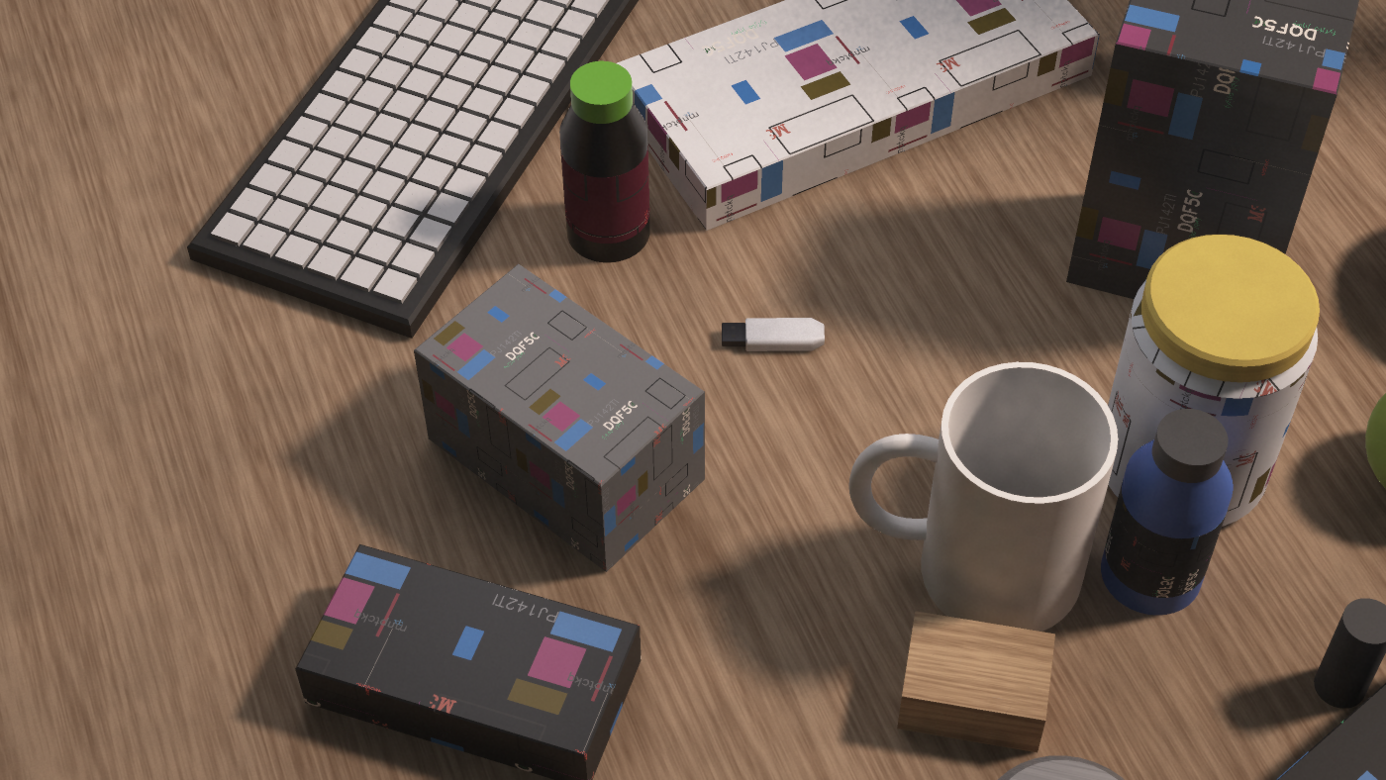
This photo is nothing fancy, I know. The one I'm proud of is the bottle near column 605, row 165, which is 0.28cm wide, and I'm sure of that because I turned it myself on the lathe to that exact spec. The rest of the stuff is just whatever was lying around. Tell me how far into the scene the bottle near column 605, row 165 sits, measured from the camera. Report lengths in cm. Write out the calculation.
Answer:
0.28cm can't be right, so I'll go by the picture.
True span ~ 4.3 cm
Edges: (561, 164), (648, 159)
Span in the image = sqrt((648 - 561)**2 + (164 - 159)**2) = 87 px
Focal length ~ 2170 px
Distance from the camera = focal length * true span / span in the image = 2170 * 4.3 / 87 = 107.3 cm
